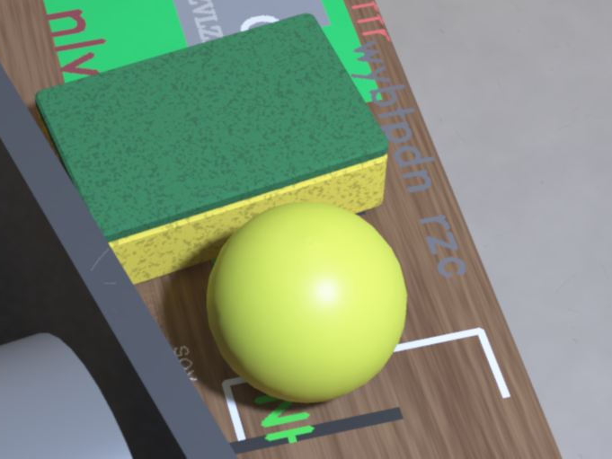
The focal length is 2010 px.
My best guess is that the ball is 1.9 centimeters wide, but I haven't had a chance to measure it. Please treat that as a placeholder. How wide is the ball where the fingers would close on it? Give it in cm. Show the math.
Depth ~ 65.9 cm
Edge pixels: (207, 302), (405, 302)
Apparent size = 405 - 207 = 198 px
Physical size = depth * apparent size / focal length = 65.9 * 198 / 2010 = 6.5 cm
